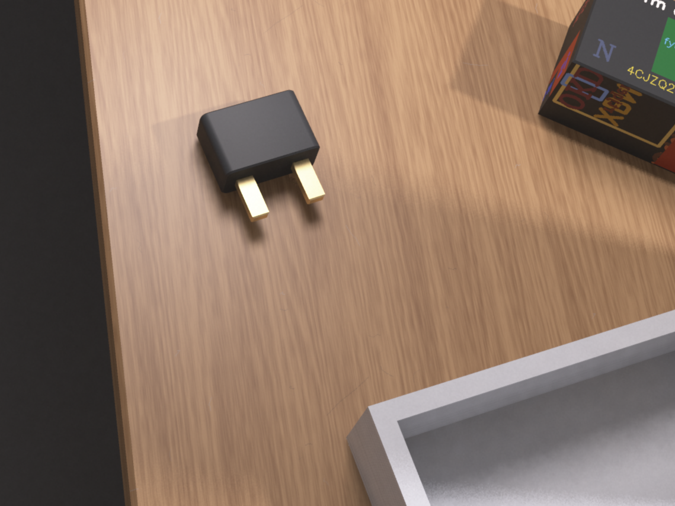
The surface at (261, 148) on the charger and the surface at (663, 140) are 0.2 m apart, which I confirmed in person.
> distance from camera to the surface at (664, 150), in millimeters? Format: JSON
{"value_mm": 655}
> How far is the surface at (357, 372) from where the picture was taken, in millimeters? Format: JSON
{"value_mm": 592}
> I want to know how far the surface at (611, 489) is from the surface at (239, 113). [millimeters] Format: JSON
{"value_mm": 239}
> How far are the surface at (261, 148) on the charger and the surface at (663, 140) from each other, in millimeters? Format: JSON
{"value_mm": 200}
